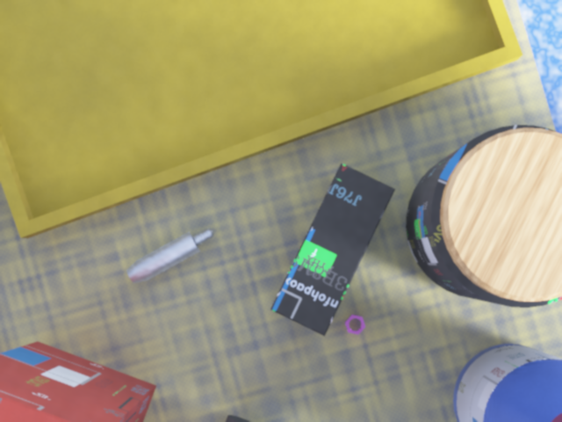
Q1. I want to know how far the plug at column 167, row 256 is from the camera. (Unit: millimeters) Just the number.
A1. 691

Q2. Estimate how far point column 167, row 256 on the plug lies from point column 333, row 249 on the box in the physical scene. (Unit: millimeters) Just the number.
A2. 107

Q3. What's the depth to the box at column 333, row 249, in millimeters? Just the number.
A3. 626

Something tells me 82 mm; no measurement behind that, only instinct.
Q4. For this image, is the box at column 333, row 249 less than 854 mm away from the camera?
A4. yes

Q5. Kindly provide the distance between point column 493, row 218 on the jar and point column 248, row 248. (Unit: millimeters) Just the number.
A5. 188

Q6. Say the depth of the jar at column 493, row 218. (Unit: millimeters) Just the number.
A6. 549

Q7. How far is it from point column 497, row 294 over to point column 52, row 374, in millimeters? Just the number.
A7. 208

